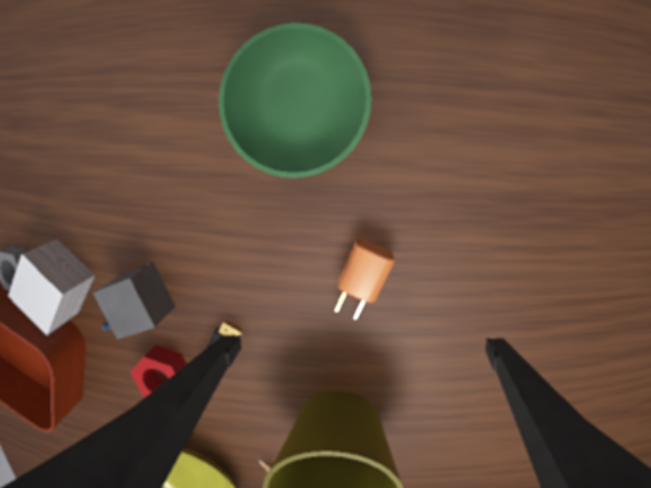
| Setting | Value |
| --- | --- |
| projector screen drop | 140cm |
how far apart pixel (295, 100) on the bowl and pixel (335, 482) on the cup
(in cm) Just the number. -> 26.5
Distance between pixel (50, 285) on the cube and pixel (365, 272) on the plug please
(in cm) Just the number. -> 21.4
